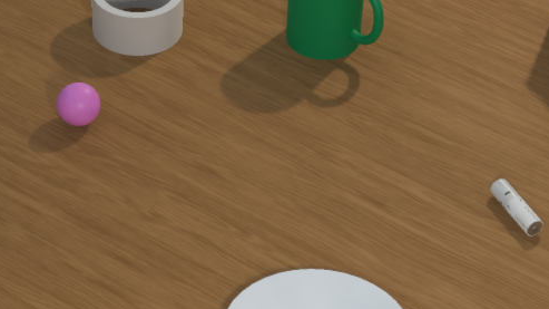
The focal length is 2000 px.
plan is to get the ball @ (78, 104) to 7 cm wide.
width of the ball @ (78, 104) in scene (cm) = 4
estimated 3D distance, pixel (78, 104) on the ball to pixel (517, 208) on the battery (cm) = 43
